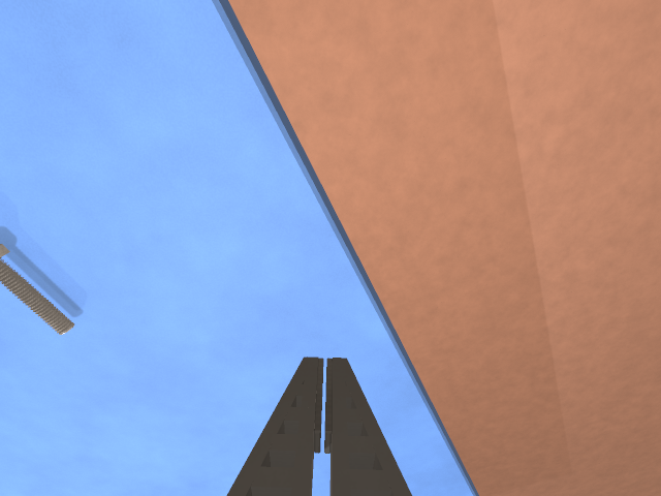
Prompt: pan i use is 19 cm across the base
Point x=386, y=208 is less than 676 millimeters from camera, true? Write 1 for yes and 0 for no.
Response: 0

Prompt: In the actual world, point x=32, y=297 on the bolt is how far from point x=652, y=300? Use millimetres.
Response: 1769 millimeters

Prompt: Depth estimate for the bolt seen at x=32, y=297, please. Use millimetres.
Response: 149 millimeters

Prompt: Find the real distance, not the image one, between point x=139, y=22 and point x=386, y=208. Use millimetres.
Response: 886 millimeters

